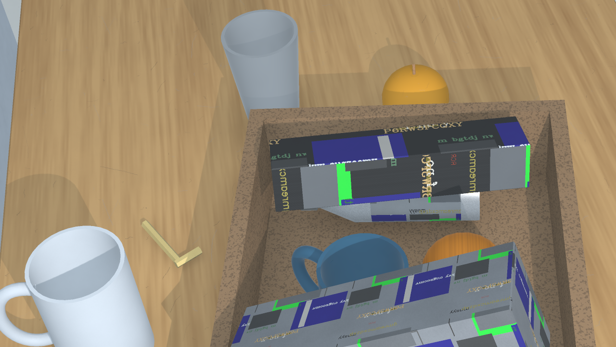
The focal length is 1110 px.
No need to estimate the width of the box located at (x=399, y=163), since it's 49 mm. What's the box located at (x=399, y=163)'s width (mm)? 49 mm
